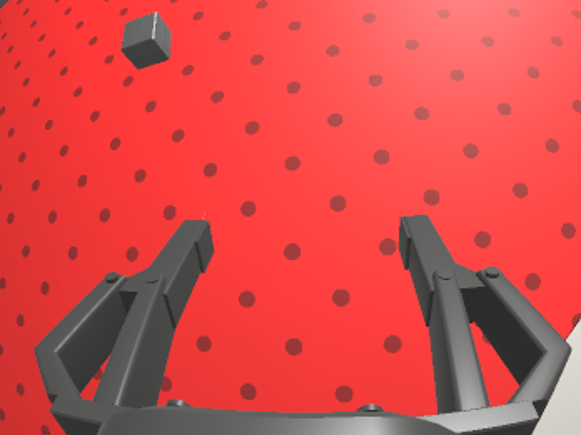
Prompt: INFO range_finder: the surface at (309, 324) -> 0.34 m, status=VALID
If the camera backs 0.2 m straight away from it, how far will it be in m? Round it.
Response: Going by the figure you gave, it's 0.54 m.

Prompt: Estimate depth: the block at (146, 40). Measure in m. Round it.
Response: It's 0.41 m away.

